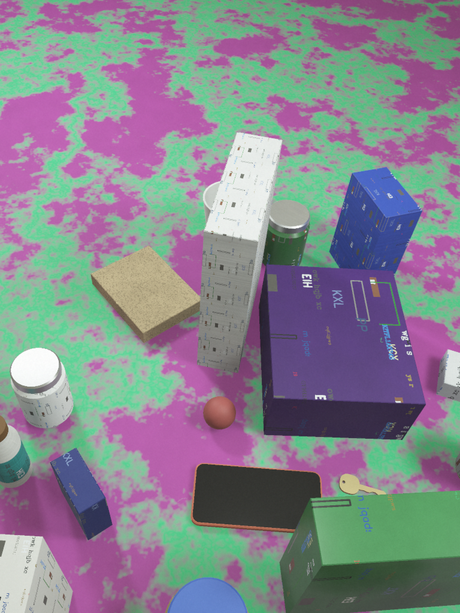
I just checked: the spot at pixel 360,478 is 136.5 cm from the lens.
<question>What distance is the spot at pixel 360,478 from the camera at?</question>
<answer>136.5 cm.</answer>
